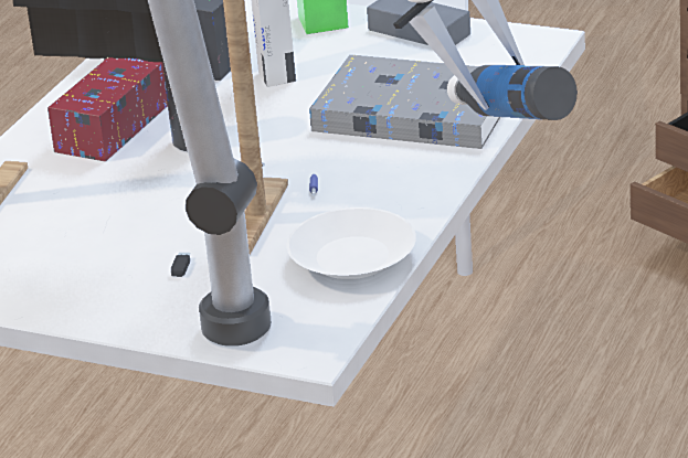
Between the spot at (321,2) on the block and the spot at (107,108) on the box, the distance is 1.3 ft.
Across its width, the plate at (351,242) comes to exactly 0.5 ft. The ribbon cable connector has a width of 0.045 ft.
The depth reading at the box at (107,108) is 9.8 ft.
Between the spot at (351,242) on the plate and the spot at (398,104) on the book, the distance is 1 ft.
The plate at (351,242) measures 0.5 ft across.
